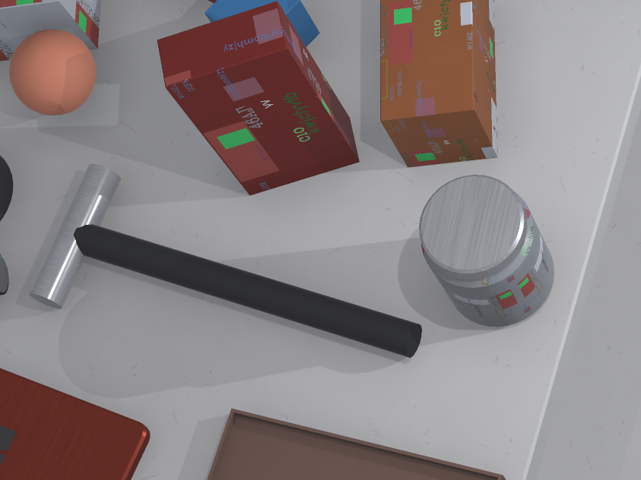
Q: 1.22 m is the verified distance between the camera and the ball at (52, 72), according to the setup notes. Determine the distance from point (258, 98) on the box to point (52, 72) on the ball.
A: 0.17 m
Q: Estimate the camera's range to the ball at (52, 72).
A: 1.22 m
